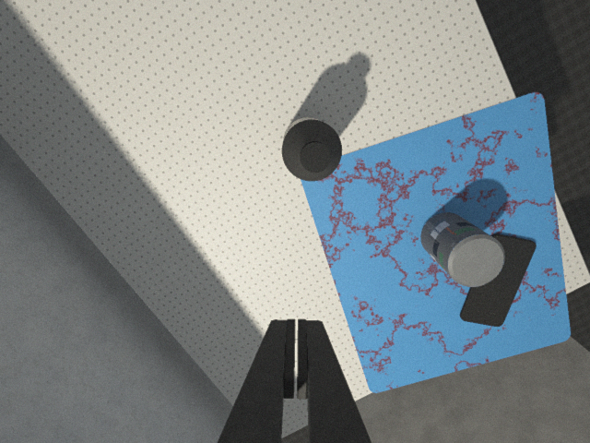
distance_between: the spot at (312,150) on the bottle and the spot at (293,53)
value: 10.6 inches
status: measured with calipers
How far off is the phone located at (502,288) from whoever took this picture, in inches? 30.1
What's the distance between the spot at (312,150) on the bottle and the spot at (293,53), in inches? 10.6
